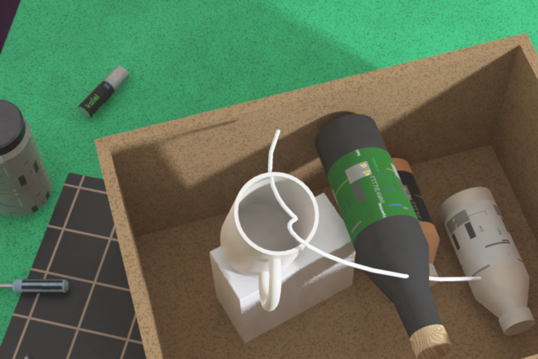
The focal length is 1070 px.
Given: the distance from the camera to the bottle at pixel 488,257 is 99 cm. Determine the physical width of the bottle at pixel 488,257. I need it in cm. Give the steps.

Distance from the camera = 99.0 cm (given)
Endpoints: (464, 273), (517, 250)
Apparent size = √((517 - 464)² + (273 - 250)²) = 58 px
Actual size = distance from the camera · apparent size / focal length = 99.0 · 58 / 1070 = 5.4 cm
